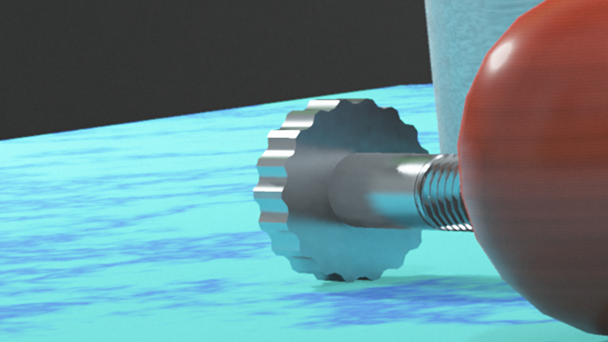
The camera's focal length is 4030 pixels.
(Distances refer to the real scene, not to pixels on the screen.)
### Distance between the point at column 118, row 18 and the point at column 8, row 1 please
about 0.115 m

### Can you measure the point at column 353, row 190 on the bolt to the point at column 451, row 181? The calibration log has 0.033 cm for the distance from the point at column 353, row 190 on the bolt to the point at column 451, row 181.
Roughly 0.033 m. The 0.033 cm figure must have the wrong number or unit.

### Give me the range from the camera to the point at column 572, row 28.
about 0.666 m

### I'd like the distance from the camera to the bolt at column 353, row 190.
about 0.824 m

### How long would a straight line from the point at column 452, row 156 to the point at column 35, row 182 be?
about 0.485 m

